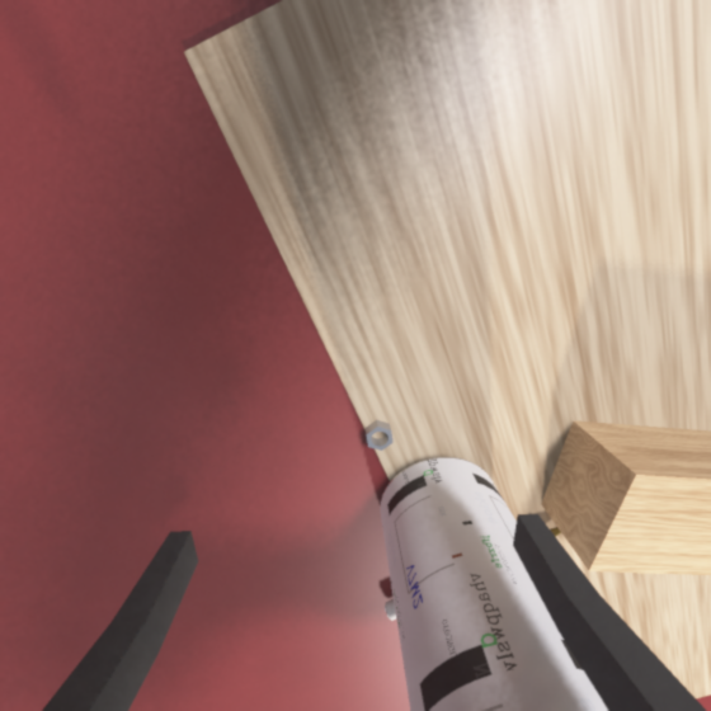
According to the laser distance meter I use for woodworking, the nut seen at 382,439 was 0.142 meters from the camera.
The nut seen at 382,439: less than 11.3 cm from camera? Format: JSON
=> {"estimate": false}
